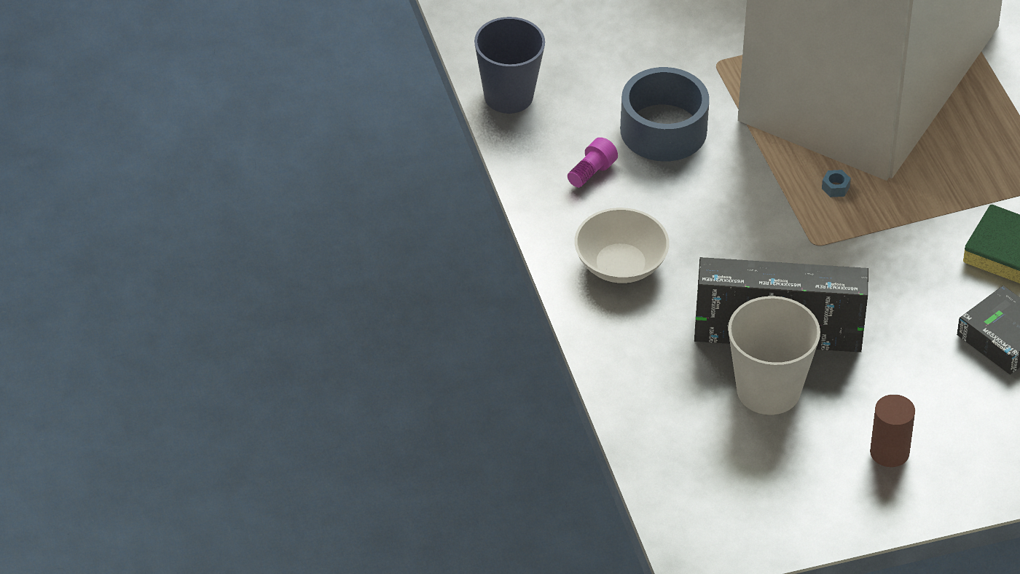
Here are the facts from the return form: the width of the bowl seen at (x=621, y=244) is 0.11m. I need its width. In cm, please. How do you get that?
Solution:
True span ~ 11.0 cm (given)
No estimate is needed, so the answer is 11.0 cm.
